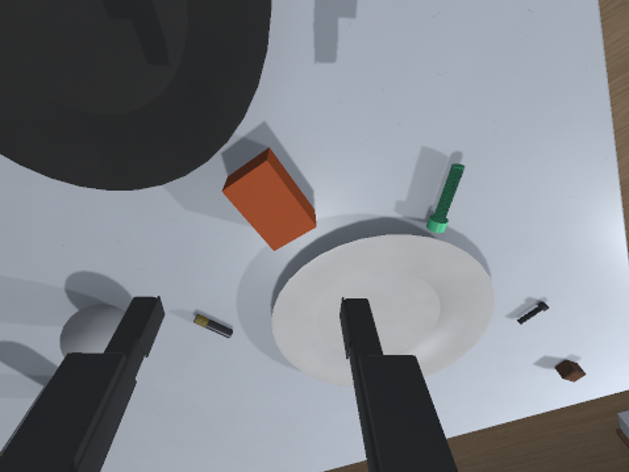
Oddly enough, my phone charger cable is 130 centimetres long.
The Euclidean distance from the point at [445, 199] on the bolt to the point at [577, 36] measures 12.4 centimetres.
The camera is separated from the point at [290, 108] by 24.7 centimetres.
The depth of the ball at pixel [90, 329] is 29 centimetres.
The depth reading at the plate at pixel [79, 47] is 21.4 centimetres.
